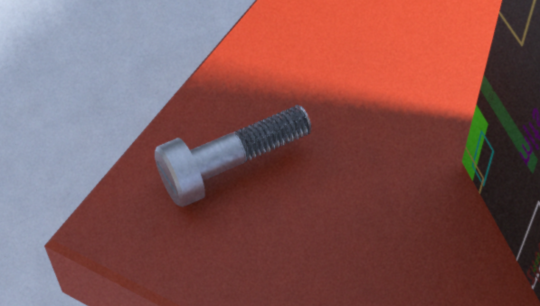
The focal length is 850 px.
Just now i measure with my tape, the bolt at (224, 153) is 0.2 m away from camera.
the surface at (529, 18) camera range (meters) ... 0.16
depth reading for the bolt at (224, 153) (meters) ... 0.2
